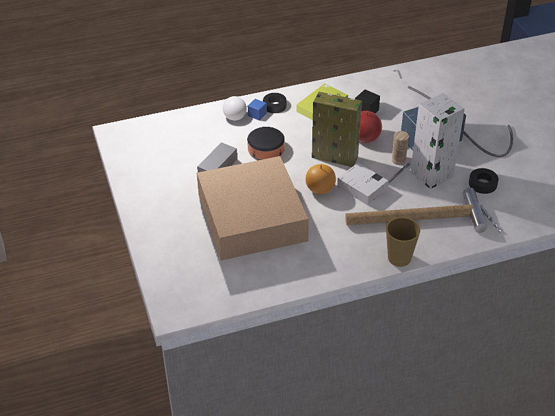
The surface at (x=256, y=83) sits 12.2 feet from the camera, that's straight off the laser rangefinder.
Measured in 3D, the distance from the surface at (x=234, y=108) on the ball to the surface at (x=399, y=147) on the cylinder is 1.3 feet.
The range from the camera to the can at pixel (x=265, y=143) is 7 feet.
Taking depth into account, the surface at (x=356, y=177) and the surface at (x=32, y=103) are 6.4 feet apart.
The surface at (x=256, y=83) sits 12.2 feet from the camera.
